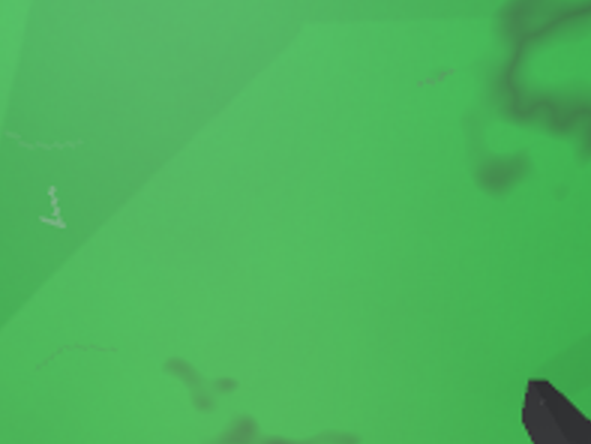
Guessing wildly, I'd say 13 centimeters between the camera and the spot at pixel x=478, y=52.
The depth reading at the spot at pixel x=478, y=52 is 10.4 centimeters.
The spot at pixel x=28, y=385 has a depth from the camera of 12.1 centimeters.
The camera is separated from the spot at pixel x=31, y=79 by 9.8 centimeters.
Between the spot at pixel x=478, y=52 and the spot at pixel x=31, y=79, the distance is 5.5 centimeters.
